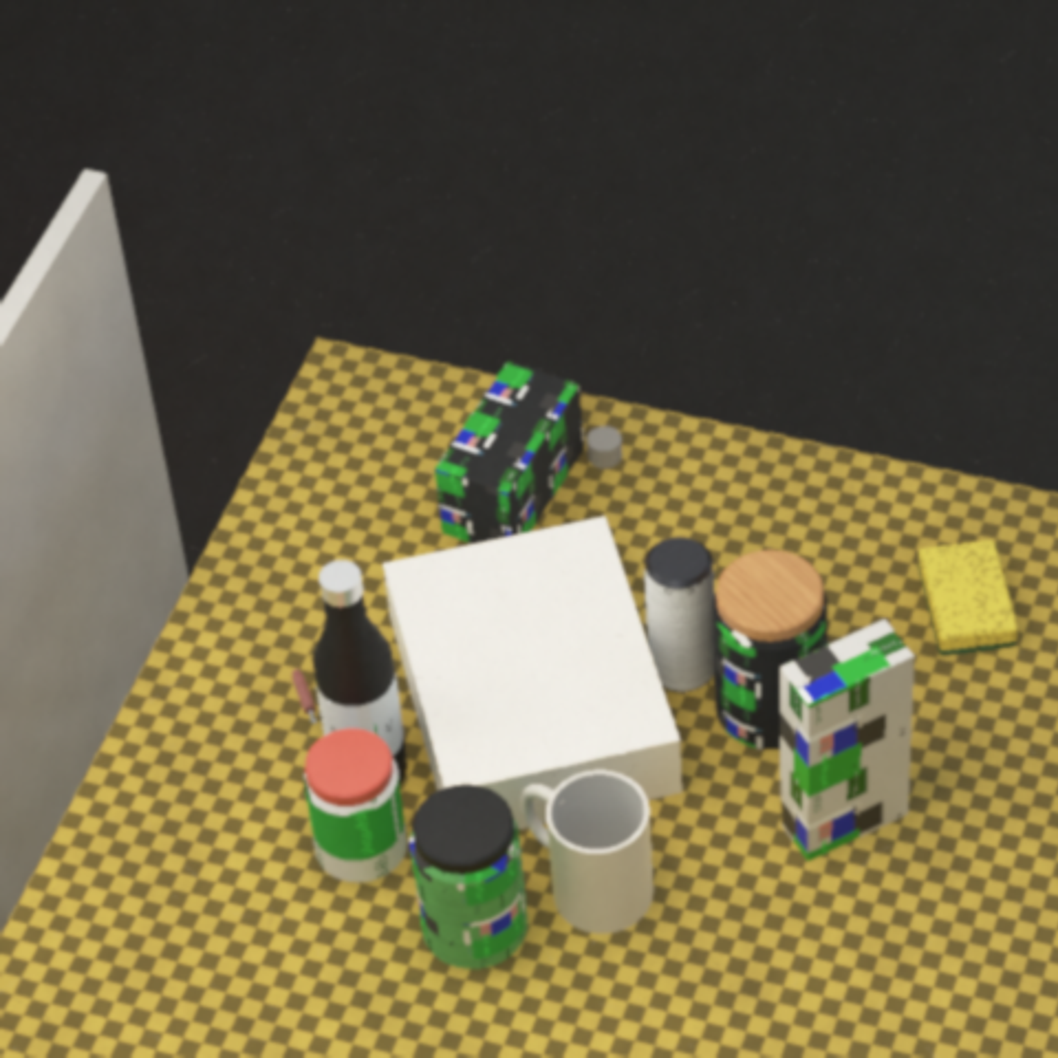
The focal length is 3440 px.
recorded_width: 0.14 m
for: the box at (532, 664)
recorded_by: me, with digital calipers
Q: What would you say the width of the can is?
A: 0.04 m.
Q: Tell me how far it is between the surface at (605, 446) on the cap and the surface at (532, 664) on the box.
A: 0.21 m.
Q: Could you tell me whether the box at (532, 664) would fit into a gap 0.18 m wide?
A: Yes.
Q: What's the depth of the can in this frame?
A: 1.99 m.
